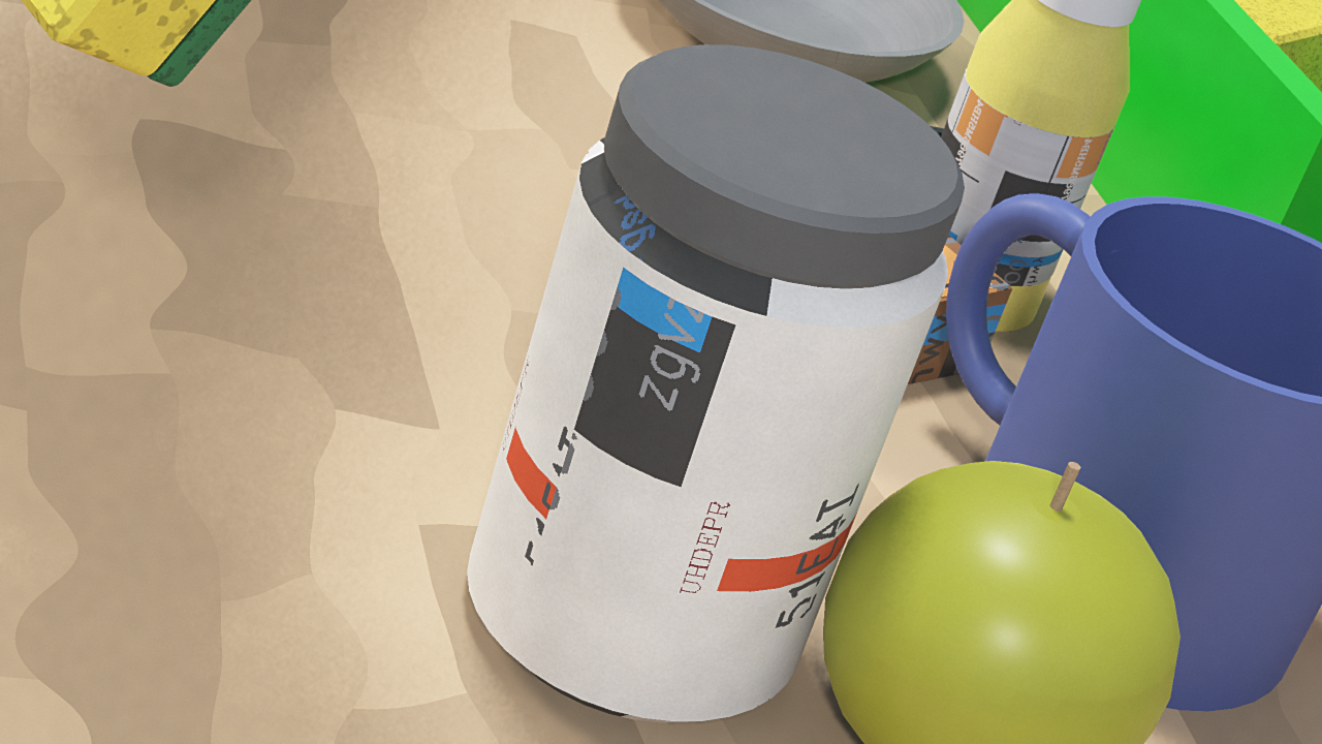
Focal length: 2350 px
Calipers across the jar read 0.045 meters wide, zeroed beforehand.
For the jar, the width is 0.045 meters.
